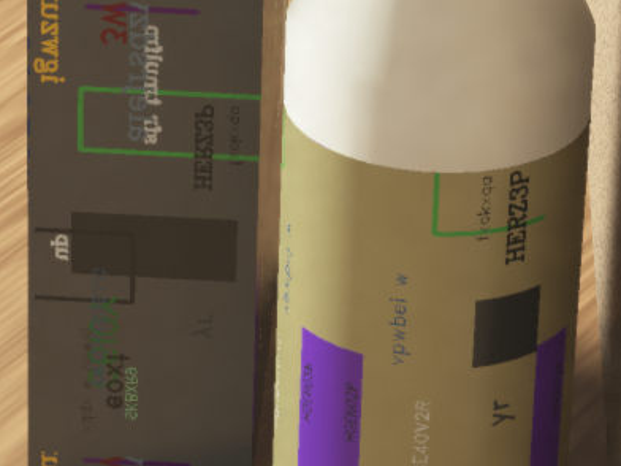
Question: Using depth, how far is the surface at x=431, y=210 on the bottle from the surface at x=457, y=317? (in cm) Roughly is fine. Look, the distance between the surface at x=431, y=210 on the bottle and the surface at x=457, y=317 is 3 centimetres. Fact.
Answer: Measured point to point, the surface at x=431, y=210 on the bottle and the surface at x=457, y=317 are 3 centimetres apart.

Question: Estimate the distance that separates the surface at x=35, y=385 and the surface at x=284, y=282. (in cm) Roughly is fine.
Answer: As the crow flies, the surface at x=35, y=385 to the surface at x=284, y=282 is 9 centimetres.

